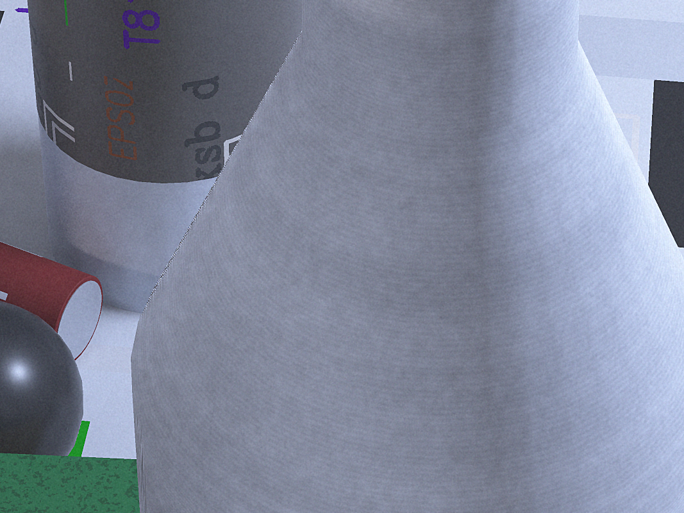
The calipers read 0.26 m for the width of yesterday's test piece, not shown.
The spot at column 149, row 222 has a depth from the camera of 0.61 m.
